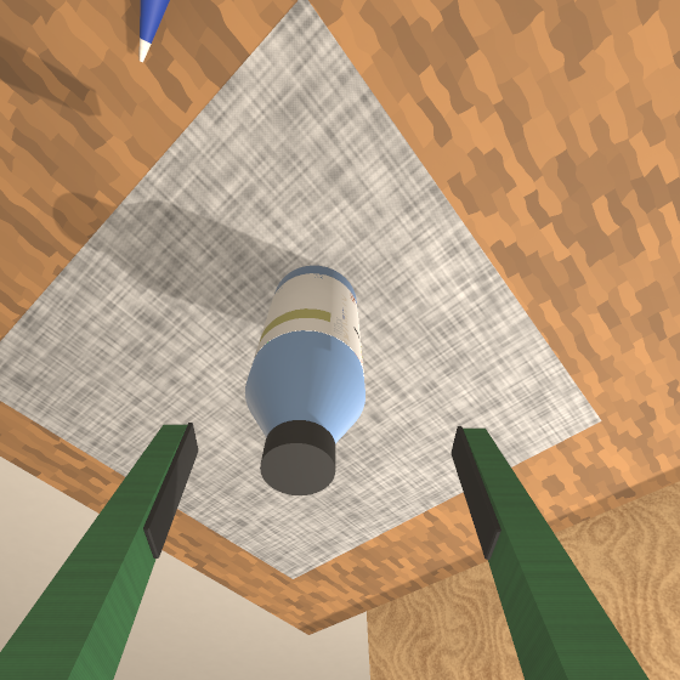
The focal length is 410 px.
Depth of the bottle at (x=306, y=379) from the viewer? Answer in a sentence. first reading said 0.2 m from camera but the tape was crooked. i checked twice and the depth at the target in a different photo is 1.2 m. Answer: The camera sees the bottle at (x=306, y=379) at a depth of 0.18 m.
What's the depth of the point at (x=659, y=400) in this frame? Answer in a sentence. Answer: Seen from the camera, the point at (x=659, y=400) lies at a depth of 0.34 m.
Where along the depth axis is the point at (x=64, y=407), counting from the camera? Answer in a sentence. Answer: The depth of the point at (x=64, y=407) is 0.34 m.
